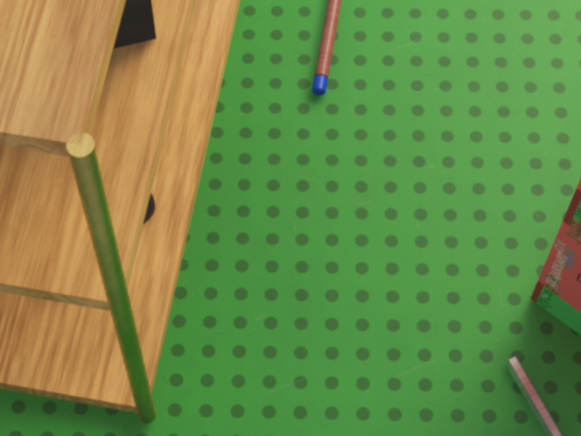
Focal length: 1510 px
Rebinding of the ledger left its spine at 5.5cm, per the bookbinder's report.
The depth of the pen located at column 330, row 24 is 84cm.
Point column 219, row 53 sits 82.8cm from the camera.
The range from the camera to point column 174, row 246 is 78cm.
